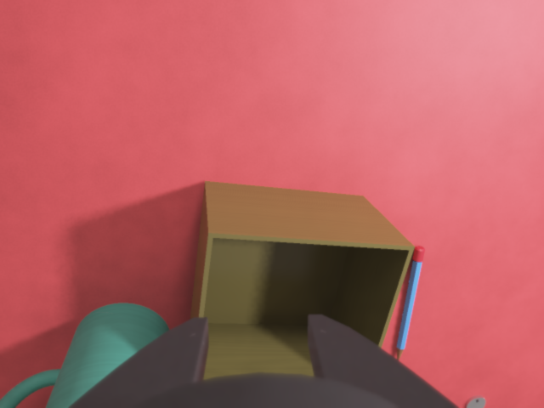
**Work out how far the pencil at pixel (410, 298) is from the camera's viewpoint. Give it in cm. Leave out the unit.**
31.9

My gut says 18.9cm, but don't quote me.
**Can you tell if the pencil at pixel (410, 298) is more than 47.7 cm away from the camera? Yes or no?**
no

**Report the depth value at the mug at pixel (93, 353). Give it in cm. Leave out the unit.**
24

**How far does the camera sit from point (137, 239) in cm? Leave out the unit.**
26.7

